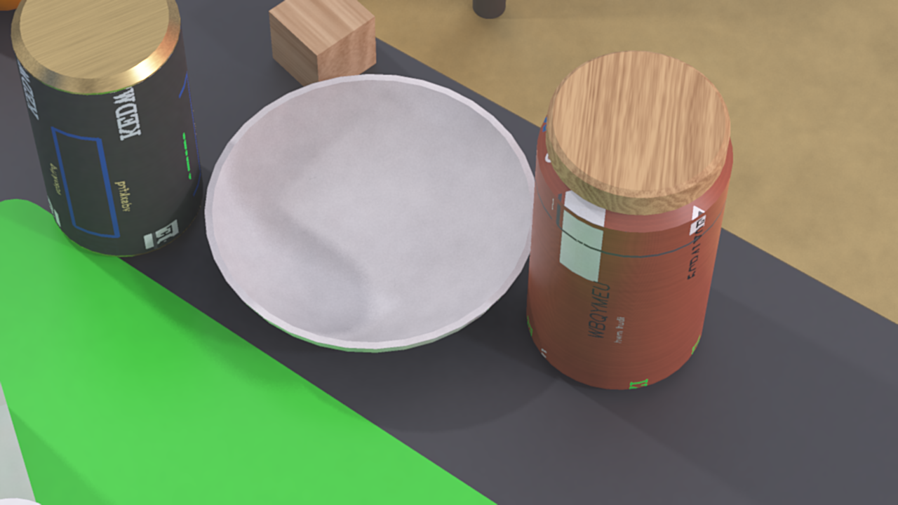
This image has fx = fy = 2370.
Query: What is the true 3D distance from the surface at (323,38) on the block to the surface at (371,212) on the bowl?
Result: A straight line from the surface at (323,38) on the block to the surface at (371,212) on the bowl would be 8.1cm long.
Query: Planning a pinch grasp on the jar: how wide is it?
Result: The jar has a width of 7.2cm.
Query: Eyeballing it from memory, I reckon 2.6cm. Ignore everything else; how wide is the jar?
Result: The width of the jar is 7.2cm.
